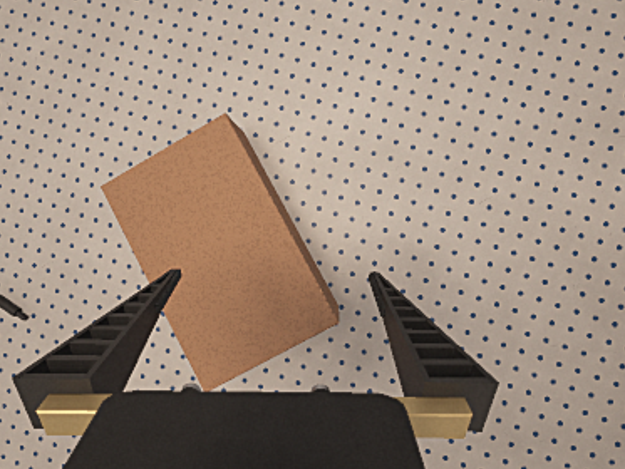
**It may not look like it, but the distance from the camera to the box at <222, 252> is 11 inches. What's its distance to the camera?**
11 inches.

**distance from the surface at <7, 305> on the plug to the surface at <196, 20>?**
14.1 inches.

